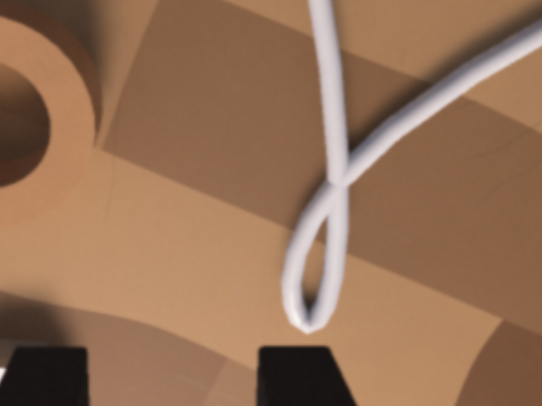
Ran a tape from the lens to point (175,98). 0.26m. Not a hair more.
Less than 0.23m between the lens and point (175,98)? Nope.
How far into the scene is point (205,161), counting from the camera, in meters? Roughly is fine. 0.27m.
